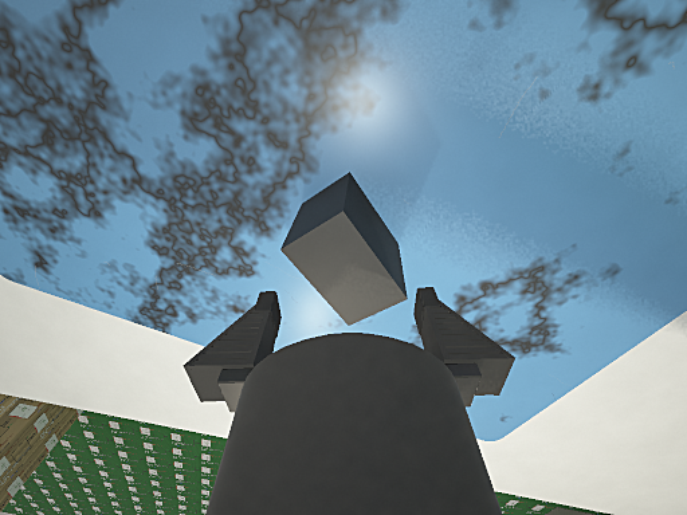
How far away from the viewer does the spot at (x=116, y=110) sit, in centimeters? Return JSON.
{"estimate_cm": 20.1}

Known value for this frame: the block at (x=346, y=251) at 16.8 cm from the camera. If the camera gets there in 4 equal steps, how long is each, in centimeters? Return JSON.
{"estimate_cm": 4.2}

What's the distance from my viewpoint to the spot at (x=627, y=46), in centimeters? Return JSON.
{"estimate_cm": 16.5}

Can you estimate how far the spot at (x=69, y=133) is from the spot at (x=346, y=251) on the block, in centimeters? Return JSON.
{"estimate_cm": 20.7}

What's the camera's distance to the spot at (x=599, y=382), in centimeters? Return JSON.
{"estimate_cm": 30.5}

